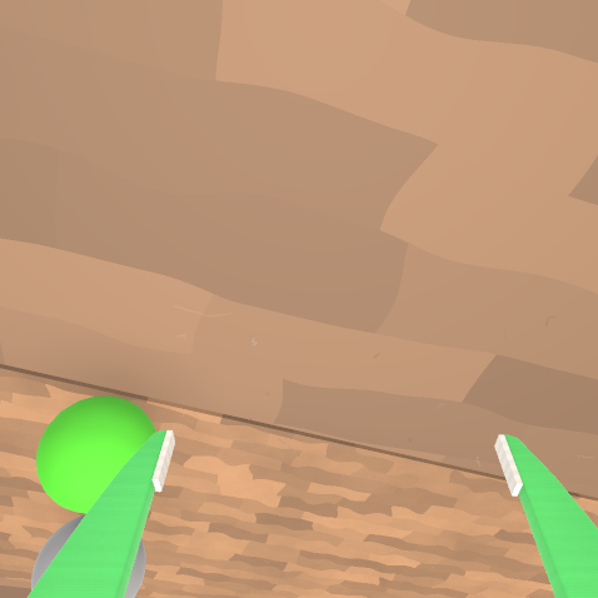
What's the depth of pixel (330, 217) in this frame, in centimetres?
Pixel (330, 217) sits about 20.4 centimeters away.
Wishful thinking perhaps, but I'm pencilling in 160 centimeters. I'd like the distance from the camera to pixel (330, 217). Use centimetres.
Maybe 20.4 centimeters.
